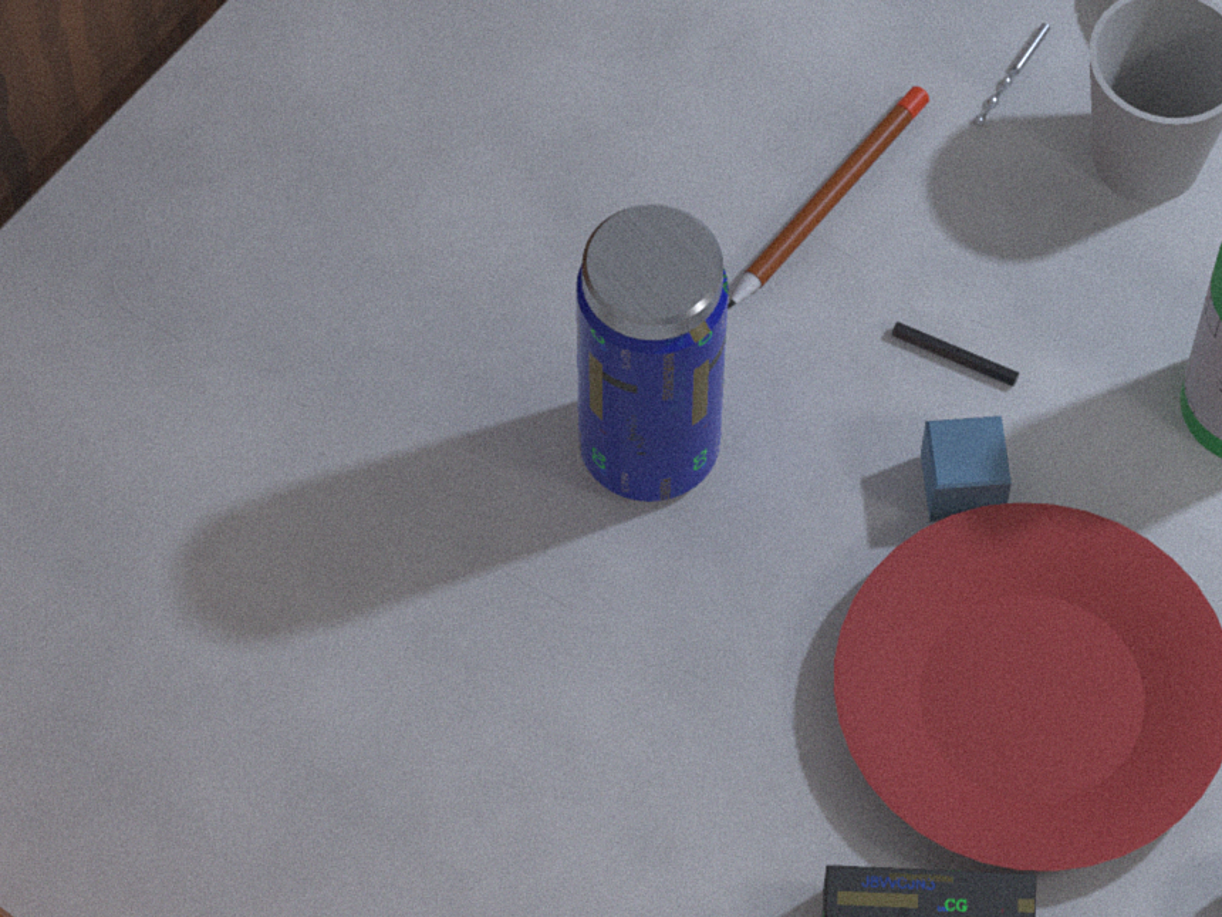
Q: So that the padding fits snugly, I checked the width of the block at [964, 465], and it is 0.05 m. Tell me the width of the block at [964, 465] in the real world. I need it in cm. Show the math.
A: True size = 5.0 cm, as given
So the width is 5.0 cm.
